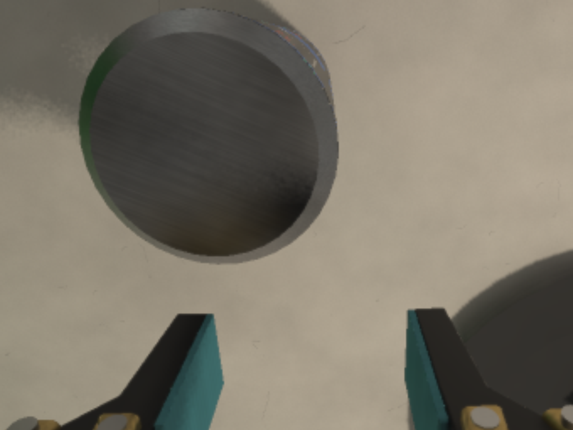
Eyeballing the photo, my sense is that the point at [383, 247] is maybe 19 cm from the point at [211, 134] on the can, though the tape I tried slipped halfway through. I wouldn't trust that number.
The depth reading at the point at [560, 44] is 20 cm.
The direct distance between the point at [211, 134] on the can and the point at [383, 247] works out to 17 cm.
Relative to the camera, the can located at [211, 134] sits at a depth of 9 cm.
